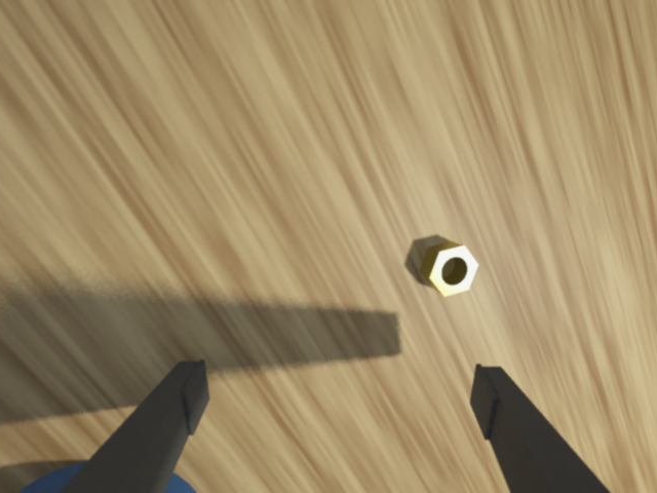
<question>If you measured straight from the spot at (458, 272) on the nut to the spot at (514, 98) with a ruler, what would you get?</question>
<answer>Approx. 0.063 metres.</answer>
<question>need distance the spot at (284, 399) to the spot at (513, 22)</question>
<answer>Approx. 0.148 metres.</answer>
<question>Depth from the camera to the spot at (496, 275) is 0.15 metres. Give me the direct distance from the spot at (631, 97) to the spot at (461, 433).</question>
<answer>Approx. 0.152 metres.</answer>
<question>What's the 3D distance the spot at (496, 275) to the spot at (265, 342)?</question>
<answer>Approx. 0.092 metres.</answer>
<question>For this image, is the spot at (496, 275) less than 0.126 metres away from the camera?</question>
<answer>No.</answer>
